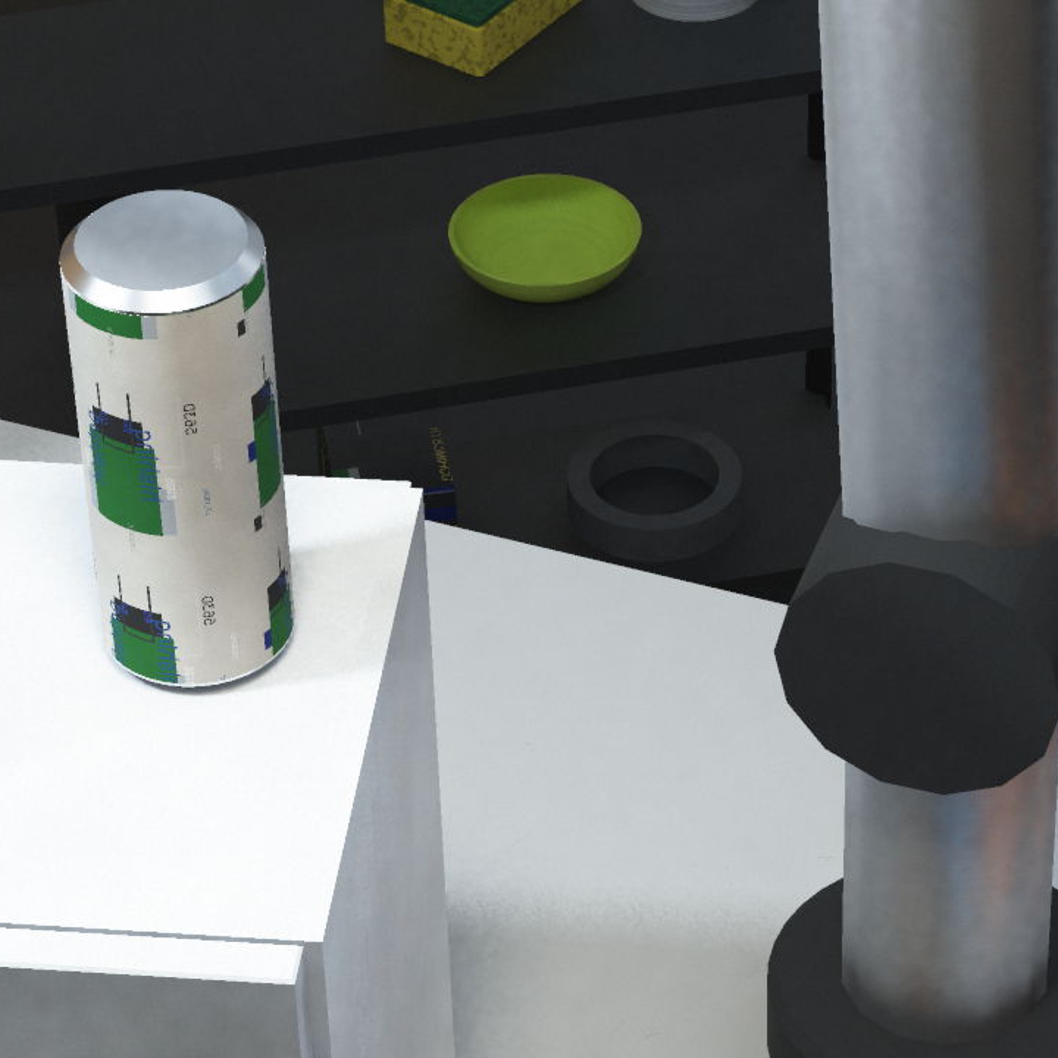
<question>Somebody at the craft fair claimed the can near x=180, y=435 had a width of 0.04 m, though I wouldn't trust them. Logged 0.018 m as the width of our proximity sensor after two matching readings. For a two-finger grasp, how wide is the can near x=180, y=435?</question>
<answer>Maybe 0.05 m.</answer>
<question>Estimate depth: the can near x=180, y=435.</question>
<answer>1.22 m from the camera.</answer>
